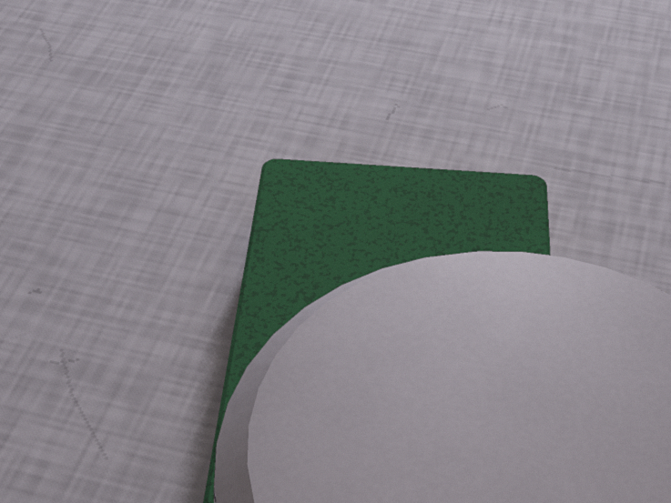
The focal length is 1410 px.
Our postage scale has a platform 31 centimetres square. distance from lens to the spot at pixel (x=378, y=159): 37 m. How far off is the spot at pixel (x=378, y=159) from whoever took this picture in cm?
I think there's been a mix-up: it looks like 37.3 centimetres, not 37 m.
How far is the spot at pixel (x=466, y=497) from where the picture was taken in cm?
About 16.1 centimetres.
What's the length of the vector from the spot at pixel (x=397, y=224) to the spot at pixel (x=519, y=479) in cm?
About 15.9 centimetres.
